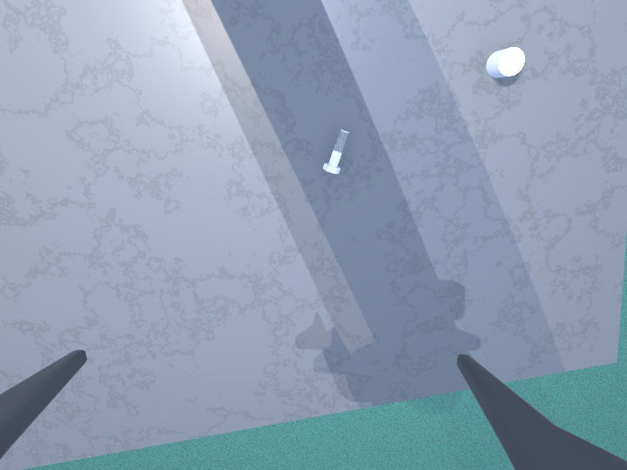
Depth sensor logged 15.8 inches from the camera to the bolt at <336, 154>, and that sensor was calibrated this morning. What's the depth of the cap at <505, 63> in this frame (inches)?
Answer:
14.2 inches
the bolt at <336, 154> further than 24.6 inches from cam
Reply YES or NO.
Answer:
NO
